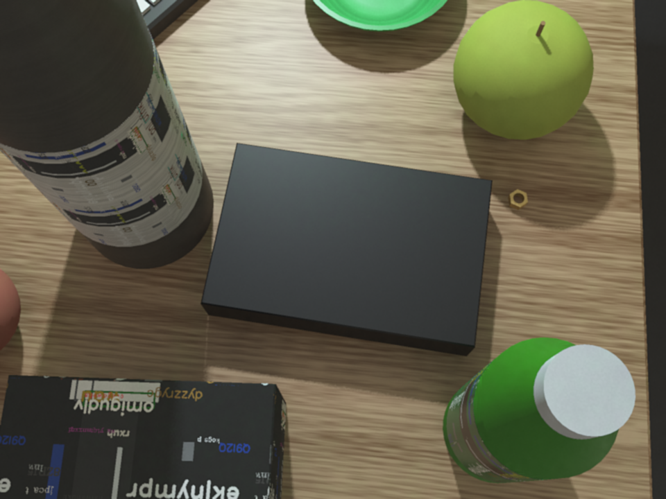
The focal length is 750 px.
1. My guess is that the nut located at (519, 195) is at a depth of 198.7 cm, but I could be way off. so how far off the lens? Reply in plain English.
The range from the camera to the nut located at (519, 195) is 43.2 cm.
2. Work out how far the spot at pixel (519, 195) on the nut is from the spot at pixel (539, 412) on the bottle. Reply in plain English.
Measured in 3D, the distance from the spot at pixel (519, 195) on the nut to the spot at pixel (539, 412) on the bottle is 20 cm.
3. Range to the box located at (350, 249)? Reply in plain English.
Seen from the camera, the box located at (350, 249) lies at a depth of 39.5 cm.
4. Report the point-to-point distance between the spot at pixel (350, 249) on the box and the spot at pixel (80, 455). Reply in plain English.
A string stretched from the spot at pixel (350, 249) on the box to the spot at pixel (80, 455) would measure 16.6 cm.
